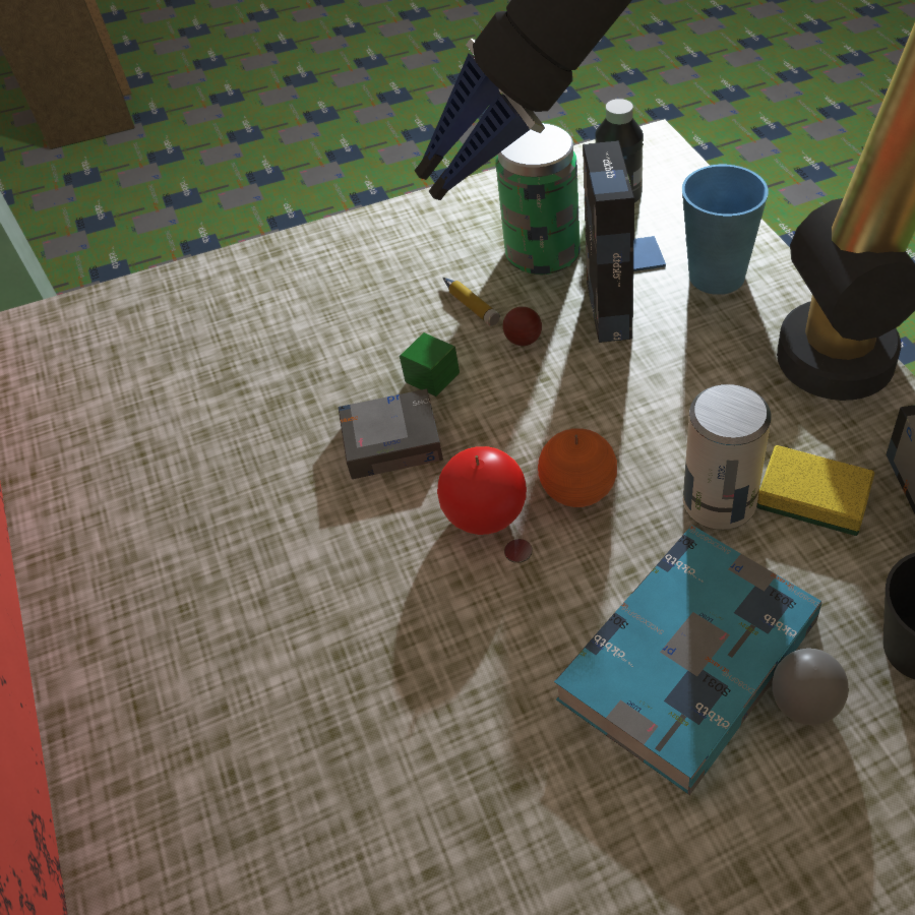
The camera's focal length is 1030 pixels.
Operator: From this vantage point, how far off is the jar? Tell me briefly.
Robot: Its depth is about 1052 mm.
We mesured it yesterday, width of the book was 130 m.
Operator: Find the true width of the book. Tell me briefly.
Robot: About 130 mm, going by the photo. Is 130 m a typo?
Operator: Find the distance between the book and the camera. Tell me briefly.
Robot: Estimated at 795 mm.
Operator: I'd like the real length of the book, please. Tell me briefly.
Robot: Probably 186 mm.
